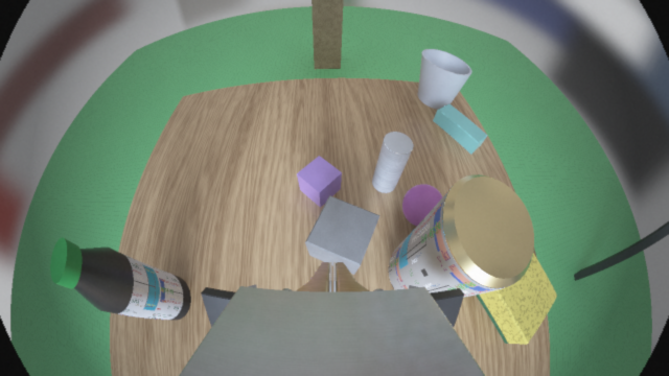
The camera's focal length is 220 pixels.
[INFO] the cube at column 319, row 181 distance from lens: 21.1 centimeters
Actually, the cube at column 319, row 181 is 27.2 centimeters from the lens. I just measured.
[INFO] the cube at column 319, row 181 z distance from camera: 27.2 centimeters
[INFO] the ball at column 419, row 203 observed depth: 24.8 centimeters
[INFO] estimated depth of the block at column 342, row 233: 21.9 centimeters
